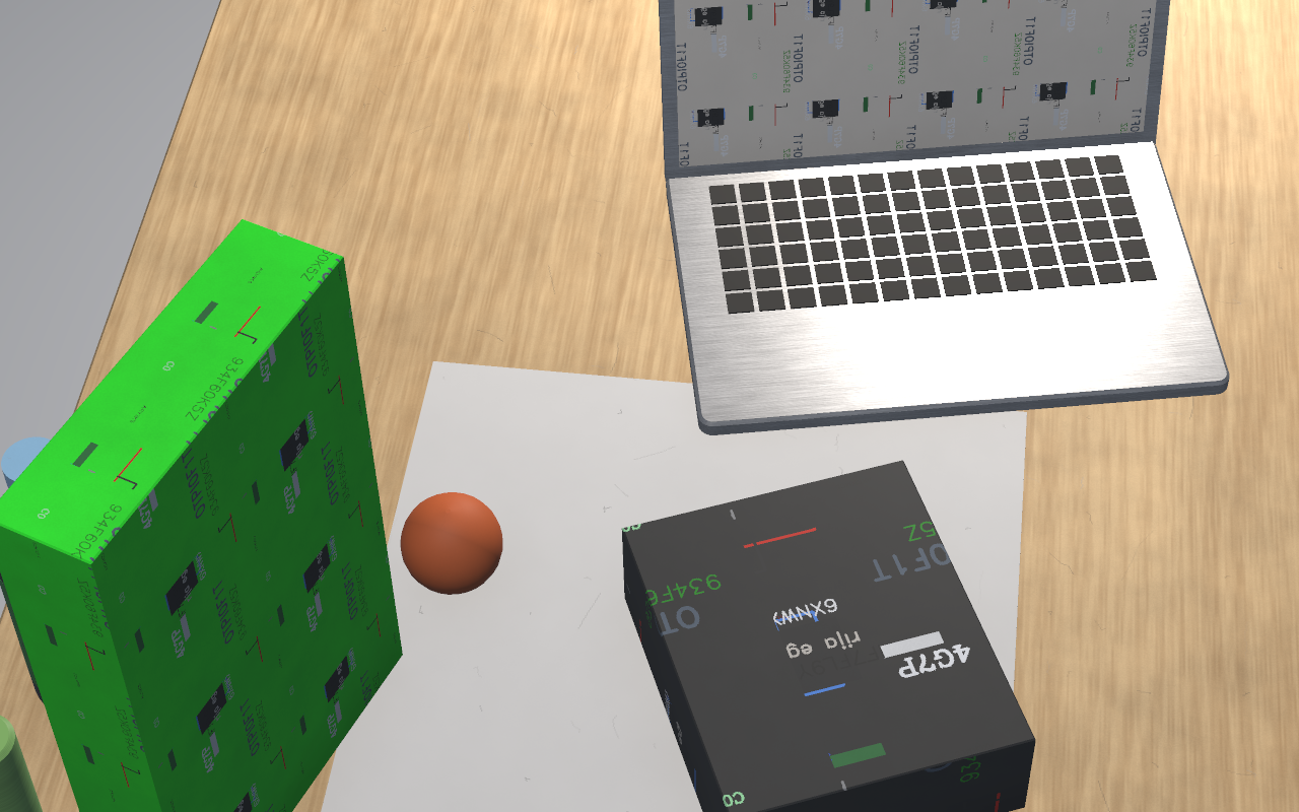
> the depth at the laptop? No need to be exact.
1.7 meters.
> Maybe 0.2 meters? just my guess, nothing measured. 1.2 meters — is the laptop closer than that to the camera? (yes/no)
No.
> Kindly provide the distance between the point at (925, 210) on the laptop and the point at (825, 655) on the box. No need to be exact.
0.4 meters.
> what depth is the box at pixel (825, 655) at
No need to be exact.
1.4 meters.
